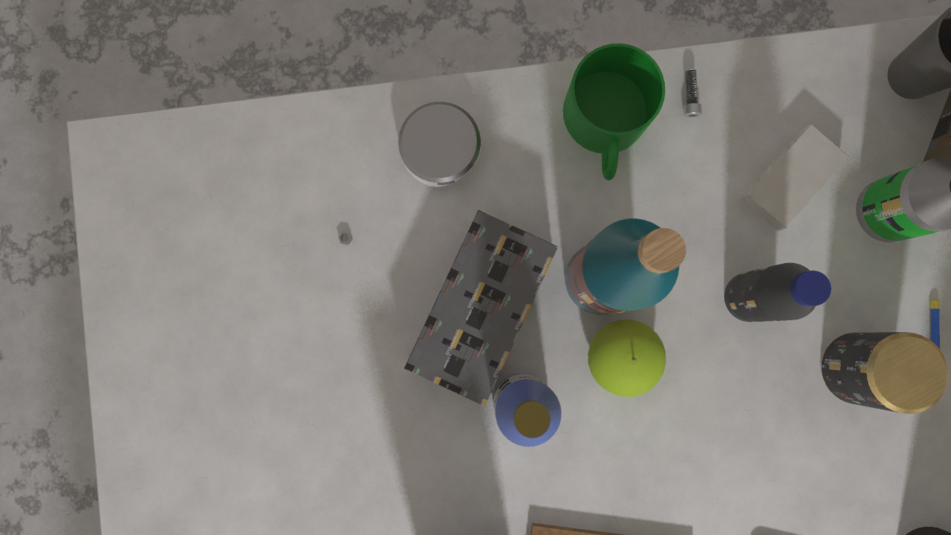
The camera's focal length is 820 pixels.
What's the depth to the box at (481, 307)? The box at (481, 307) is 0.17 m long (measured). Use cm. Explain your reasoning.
Actual size ~ 17.0 cm (your figure)
Opposite edges: (444, 387), (517, 228)
Size in the image = sqrt((517 - 444)**2 + (387 - 228)**2) = 175 px
Depth = focal length * actual size / size in the image = 820 * 17.0 / 175 = 79.7 cm
